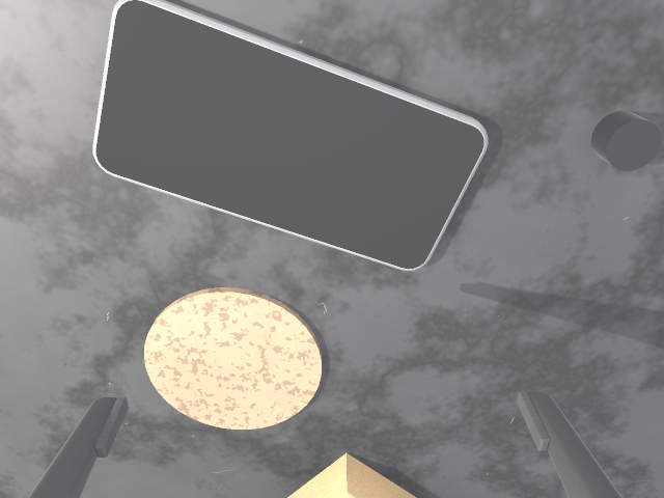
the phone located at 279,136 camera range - 0.211 metres
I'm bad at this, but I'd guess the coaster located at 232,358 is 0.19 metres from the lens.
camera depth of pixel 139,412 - 0.296 metres
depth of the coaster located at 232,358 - 0.271 metres
